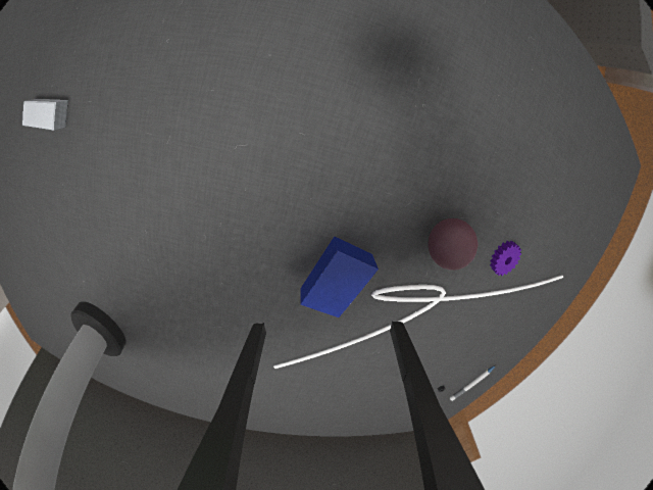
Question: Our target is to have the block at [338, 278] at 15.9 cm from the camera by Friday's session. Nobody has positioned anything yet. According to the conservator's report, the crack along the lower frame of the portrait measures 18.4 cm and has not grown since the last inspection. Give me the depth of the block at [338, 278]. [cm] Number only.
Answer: 18

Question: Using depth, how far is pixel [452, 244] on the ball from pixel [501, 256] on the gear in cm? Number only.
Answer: 9.4

